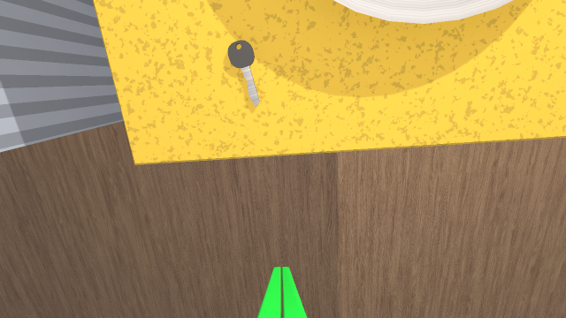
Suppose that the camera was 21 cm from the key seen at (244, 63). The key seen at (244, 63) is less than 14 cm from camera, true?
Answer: No
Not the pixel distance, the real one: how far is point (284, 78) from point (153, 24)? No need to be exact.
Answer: About 11 cm
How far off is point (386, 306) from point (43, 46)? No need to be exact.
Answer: About 159 cm
